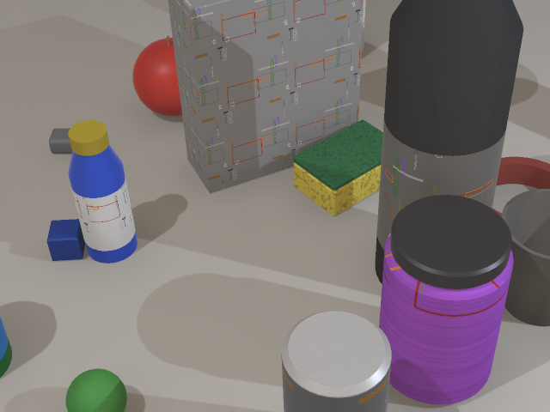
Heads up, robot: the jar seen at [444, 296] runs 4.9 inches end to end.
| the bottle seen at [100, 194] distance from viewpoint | 22.8 inches |
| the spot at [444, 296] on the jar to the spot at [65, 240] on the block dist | 11.1 inches |
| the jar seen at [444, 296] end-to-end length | 4.9 inches |
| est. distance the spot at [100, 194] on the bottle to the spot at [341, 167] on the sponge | 7 inches |
